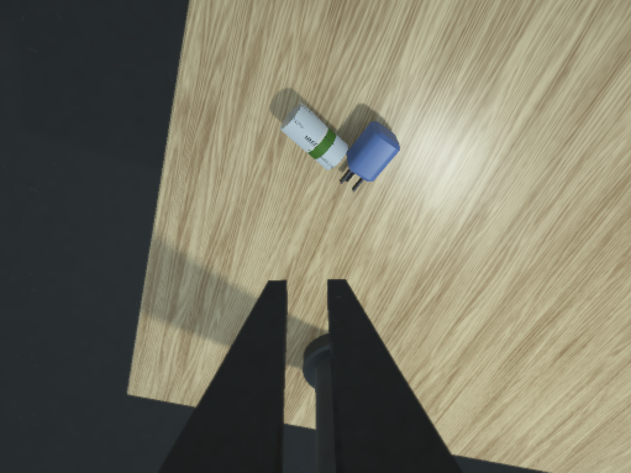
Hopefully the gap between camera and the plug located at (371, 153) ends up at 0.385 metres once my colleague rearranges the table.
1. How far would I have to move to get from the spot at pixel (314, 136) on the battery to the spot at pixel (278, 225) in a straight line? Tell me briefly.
Just about 0.104 metres.
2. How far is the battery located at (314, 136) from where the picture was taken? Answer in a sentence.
The depth is 0.329 metres.
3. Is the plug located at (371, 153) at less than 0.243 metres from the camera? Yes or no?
no
